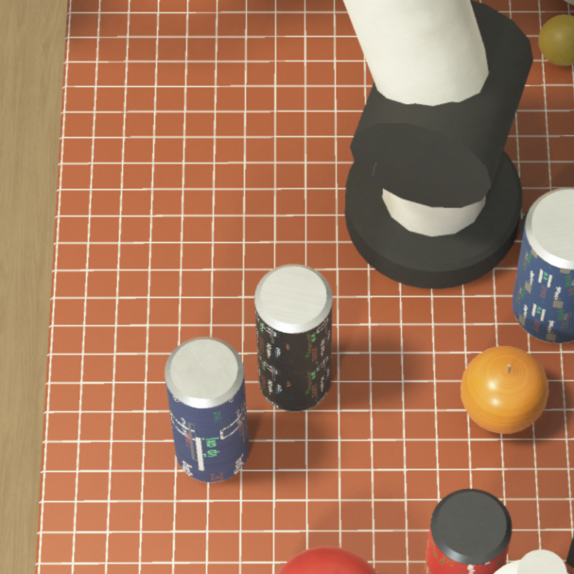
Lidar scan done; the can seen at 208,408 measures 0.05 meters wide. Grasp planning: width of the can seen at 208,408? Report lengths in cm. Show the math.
True span = 5.0 cm (given)
No estimate is needed, so the answer is 5.0 cm.
